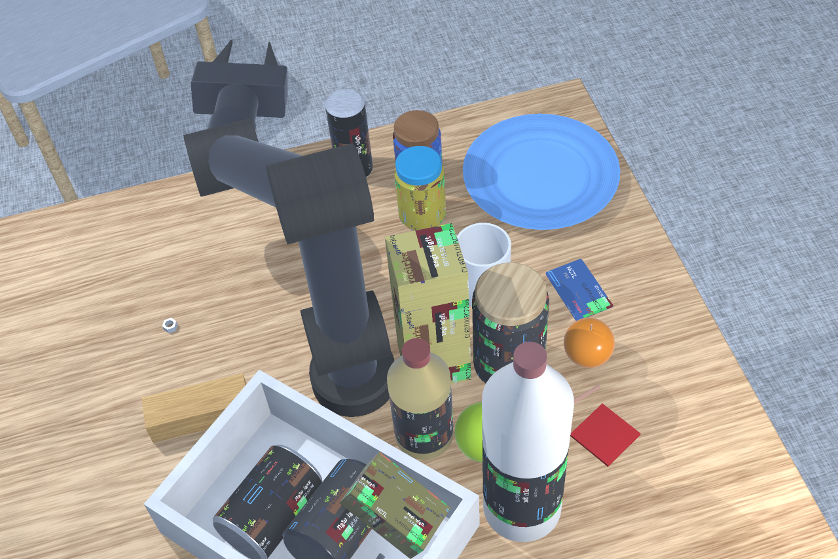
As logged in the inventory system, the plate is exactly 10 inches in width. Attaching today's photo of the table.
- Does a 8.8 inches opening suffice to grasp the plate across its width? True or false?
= false
